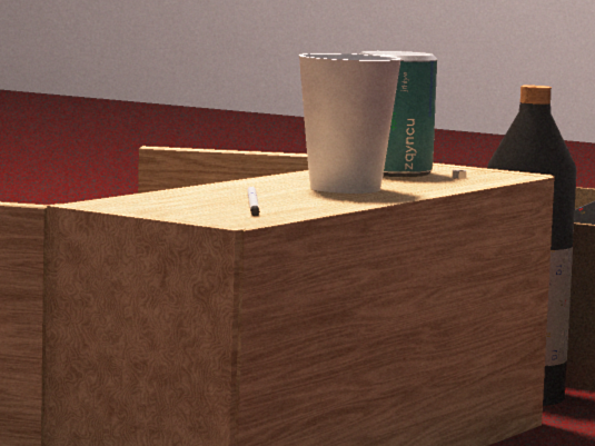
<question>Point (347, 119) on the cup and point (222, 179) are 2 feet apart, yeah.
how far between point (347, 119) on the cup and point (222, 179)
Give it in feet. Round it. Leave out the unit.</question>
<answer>2</answer>
